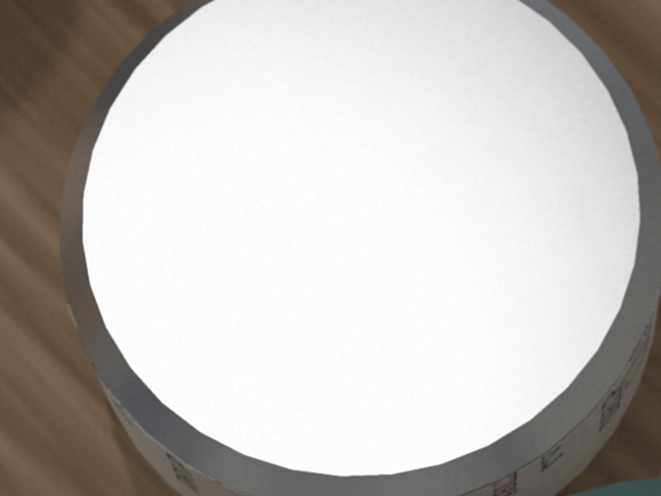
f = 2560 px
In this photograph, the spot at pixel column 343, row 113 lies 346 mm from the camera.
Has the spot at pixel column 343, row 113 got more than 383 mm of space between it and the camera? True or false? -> false
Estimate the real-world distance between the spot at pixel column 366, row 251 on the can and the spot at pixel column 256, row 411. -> 26 mm
